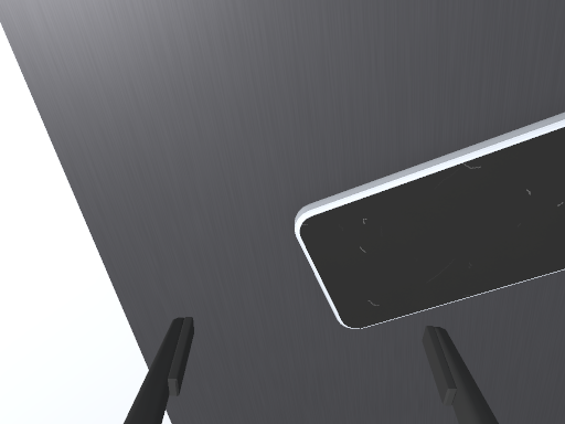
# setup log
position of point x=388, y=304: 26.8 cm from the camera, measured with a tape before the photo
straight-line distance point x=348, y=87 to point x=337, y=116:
1.4 cm.
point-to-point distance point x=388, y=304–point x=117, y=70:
18.9 cm.
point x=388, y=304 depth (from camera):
26.8 cm.
